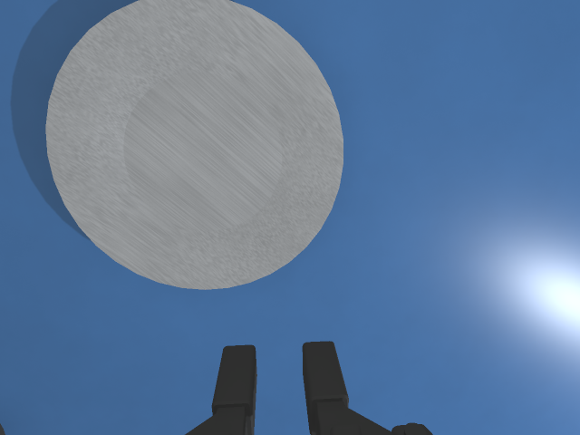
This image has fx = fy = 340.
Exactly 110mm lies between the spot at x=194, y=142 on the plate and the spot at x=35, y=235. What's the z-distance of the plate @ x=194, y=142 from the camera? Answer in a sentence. That's 188mm.
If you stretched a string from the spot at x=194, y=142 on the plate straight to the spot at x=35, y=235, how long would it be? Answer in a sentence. It comes to 110mm.
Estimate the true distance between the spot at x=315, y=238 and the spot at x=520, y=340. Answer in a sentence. It comes to 175mm.
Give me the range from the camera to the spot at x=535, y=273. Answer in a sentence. That's 233mm.
